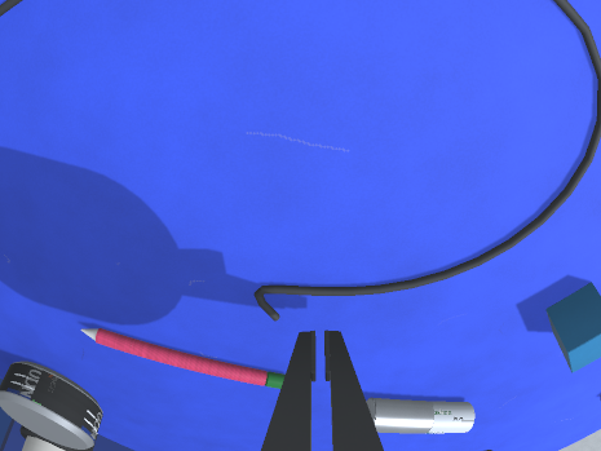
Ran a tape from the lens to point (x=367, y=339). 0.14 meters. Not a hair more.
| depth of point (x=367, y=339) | 0.14 meters |
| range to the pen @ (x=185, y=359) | 0.146 meters |
